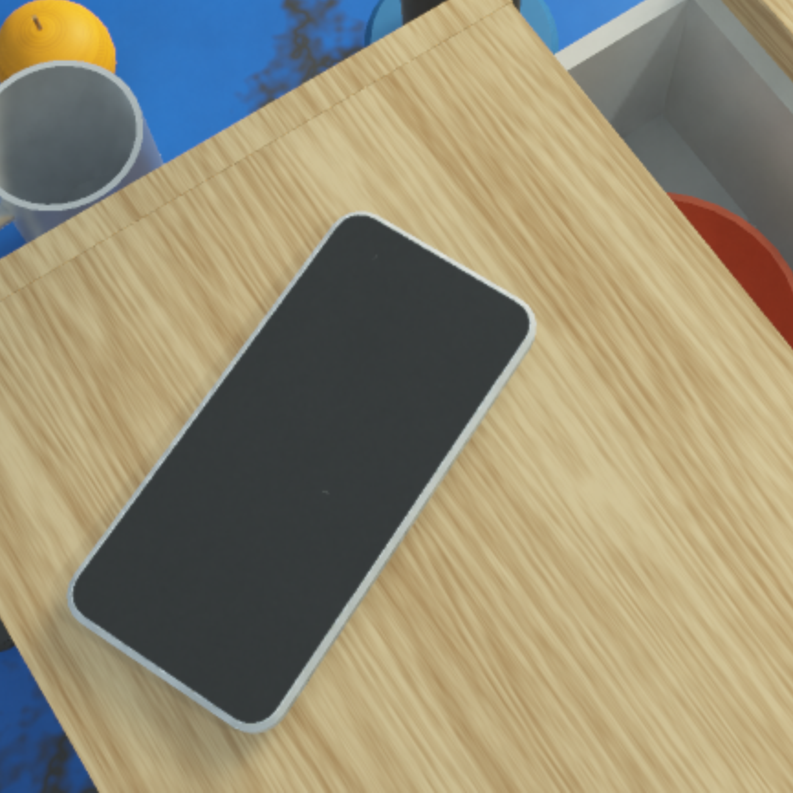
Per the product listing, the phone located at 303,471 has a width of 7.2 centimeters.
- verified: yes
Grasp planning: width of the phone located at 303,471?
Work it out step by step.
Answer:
Physical size = 7.2 cm (your figure)
Answer: 7.2 cm
